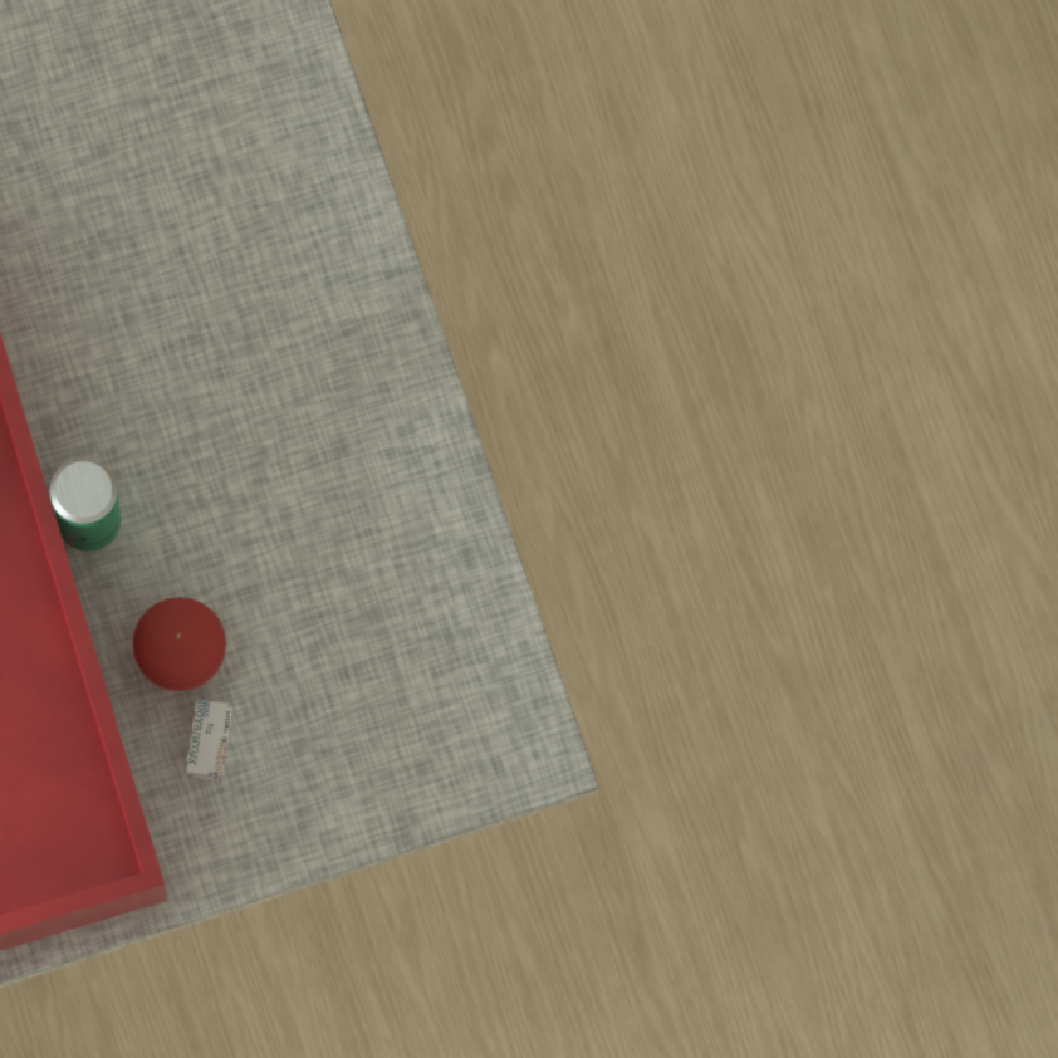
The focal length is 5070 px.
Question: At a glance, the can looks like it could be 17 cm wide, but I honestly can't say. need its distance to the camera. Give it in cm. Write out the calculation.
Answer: Actual size: about 5.0 cm
Opposite edges: (55, 511), (117, 497)
Size in pixels = sqrt((117 - 55)^2 + (511 - 497)^2) = 64 px
Distance = focal length * actual size / size in pixels = 5070 * 5.0 / 64 = 396.1 cm
